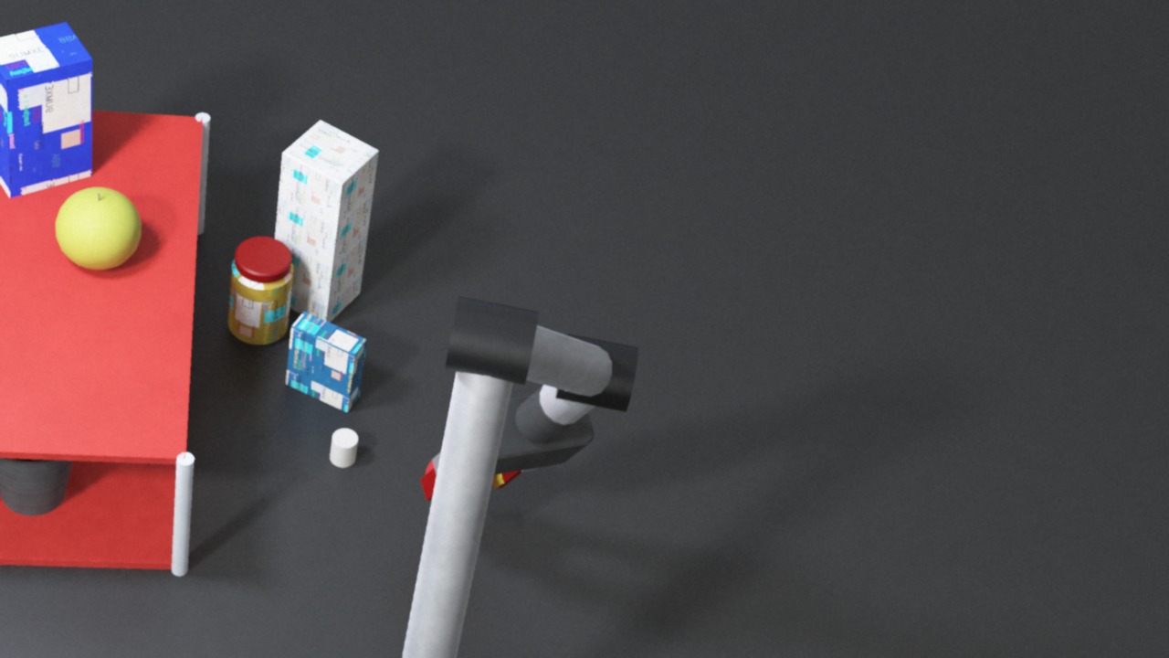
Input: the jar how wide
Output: 0.06 metres
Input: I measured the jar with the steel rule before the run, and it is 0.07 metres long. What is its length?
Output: 0.07 metres
